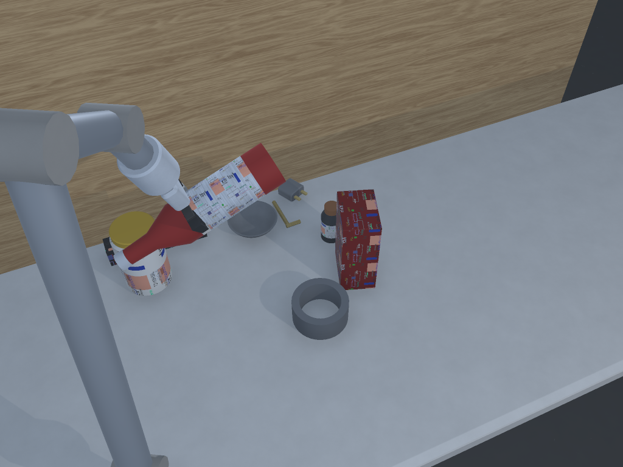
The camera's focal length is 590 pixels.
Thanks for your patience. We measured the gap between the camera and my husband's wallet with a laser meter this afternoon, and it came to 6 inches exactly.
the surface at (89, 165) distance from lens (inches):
58.7
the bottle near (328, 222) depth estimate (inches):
46.3
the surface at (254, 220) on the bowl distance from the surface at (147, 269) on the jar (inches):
10.7
